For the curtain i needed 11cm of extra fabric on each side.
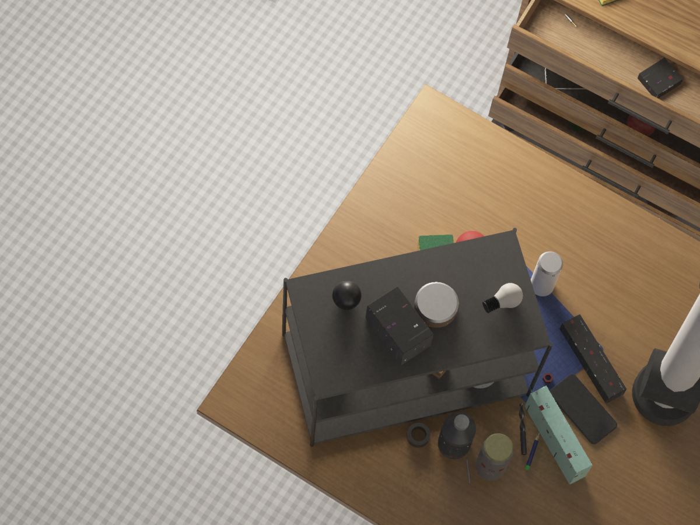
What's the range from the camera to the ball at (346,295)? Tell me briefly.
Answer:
338cm or so.
